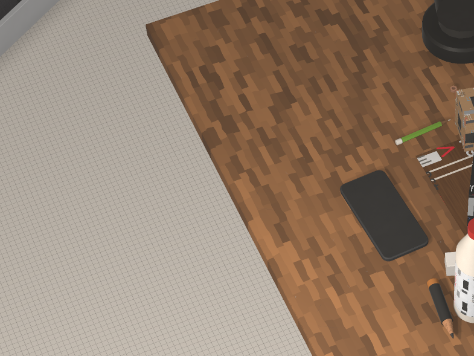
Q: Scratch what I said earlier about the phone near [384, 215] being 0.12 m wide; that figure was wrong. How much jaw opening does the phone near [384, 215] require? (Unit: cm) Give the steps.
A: Depth ~ 273.0 cm
Edges: (363, 228), (404, 202)
Span in pixels = sqrt((404 - 363)**2 + (228 - 202)**2) = 49 px
Focal length ~ 1850 px
True span = depth * span in pixels / focal length = 273.0 * 49 / 1850 = 7.2 cm
